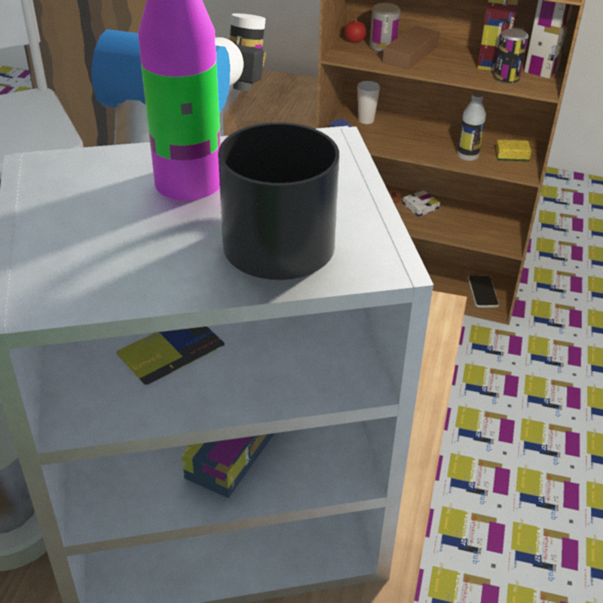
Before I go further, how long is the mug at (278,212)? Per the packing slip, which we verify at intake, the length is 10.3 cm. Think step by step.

Actual size = 10.3 cm (from the question)
So the length is 10.3 cm.
